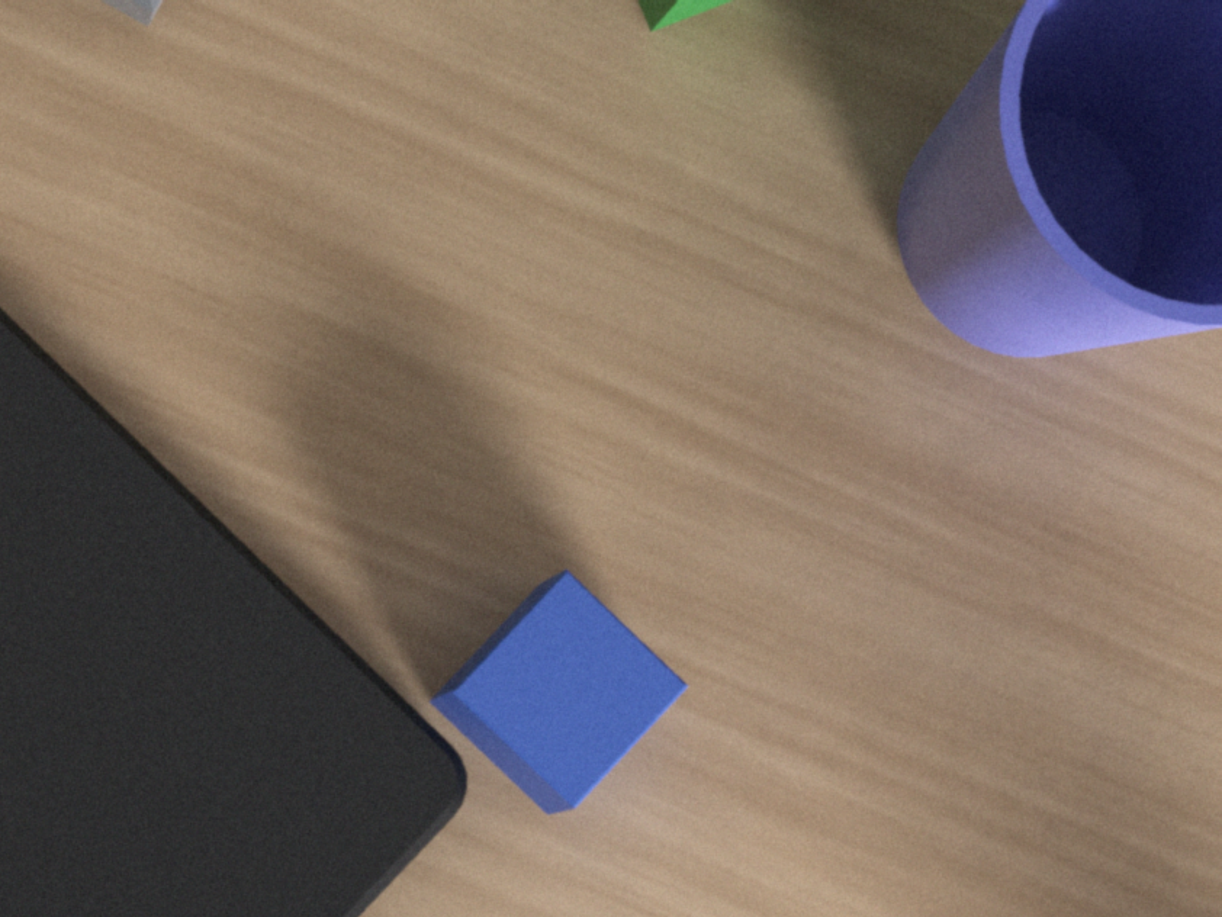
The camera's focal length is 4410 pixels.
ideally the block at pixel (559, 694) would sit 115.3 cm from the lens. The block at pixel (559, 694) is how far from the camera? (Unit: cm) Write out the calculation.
Real size: about 3.2 cm
Opposite edges: (494, 762), (624, 625)
Size in the image = sqrt((624 - 494)^2 + (762 - 625)^2) = 189 px
Depth = focal length * real size / size in the image = 4410 * 3.2 / 189 = 74.7 cm
